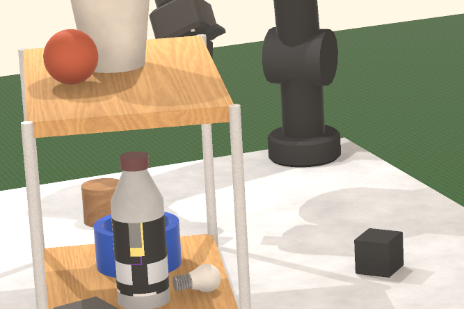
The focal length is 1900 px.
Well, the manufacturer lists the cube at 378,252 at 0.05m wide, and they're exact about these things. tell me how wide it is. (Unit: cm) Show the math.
Real size ≈ 5.0 cm (from the question)
No estimate is needed, so the answer is 5.0 cm.
